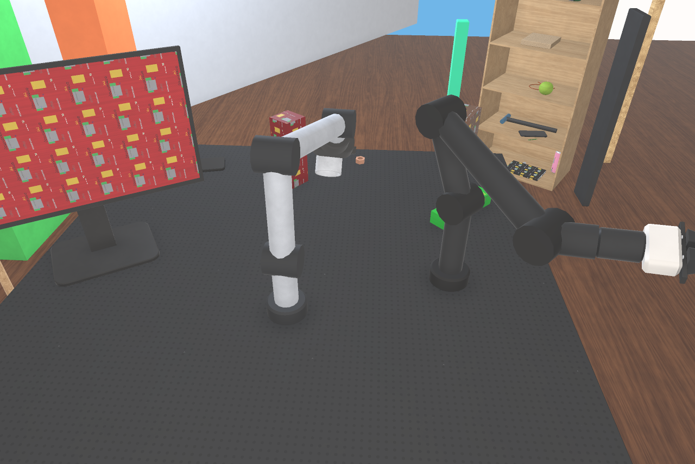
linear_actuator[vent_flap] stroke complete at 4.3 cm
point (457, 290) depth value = 107.6 cm
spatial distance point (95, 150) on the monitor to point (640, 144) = 336.9 cm
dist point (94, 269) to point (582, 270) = 198.5 cm
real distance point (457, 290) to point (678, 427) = 112.4 cm
